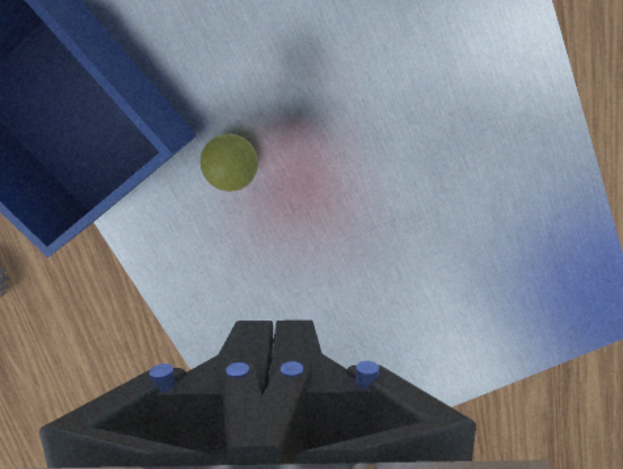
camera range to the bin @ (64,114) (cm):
35.6
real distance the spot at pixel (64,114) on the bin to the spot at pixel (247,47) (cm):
13.6
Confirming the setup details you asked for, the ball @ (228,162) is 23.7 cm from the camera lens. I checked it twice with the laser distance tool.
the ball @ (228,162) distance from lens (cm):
23.7
